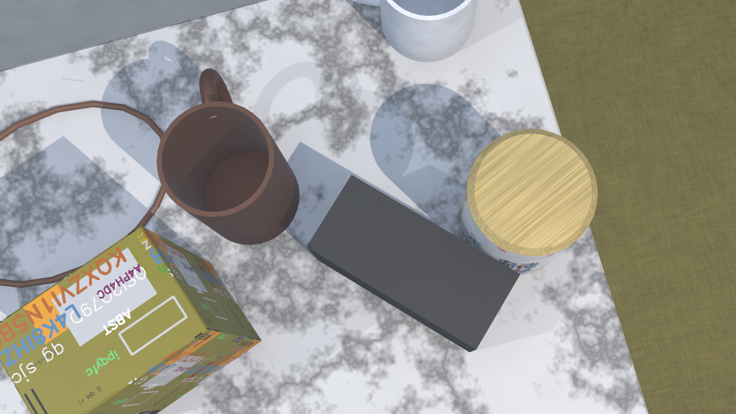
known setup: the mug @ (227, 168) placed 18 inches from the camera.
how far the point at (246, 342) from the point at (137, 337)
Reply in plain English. The straight-line distance between the point at (246, 342) and the point at (137, 337) is 3.6 inches.
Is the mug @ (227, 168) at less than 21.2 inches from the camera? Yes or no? Yes
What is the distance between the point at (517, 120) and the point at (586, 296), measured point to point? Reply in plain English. From the point at (517, 120) to the point at (586, 296) it is 3.7 inches.
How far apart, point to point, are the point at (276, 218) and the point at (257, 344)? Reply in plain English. Going straight from the point at (276, 218) to the point at (257, 344) covers 2.6 inches.
